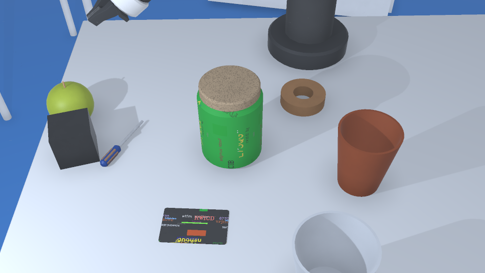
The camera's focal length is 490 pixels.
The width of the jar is 8.3 centimeters.
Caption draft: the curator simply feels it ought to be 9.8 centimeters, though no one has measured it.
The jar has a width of 8.3 centimeters.
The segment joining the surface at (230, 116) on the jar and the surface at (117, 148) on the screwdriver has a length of 19.4 centimeters.
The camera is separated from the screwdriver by 71.4 centimeters.
